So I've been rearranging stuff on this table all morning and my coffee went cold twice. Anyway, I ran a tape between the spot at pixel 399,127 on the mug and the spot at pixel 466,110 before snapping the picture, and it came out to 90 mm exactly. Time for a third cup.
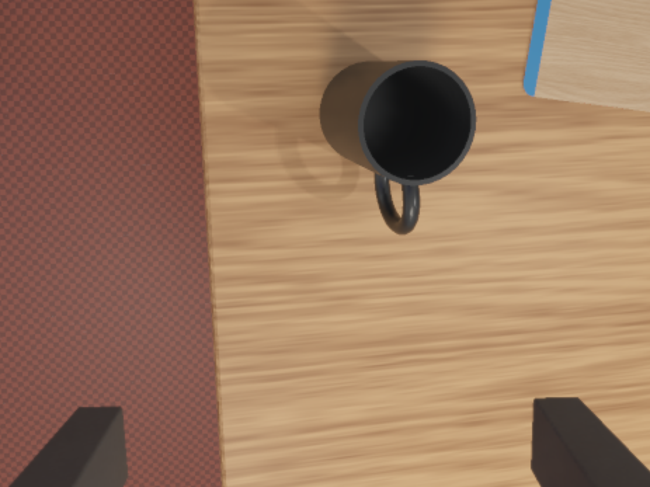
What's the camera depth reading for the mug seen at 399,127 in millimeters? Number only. 492
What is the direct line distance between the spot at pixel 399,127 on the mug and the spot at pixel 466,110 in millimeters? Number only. 90
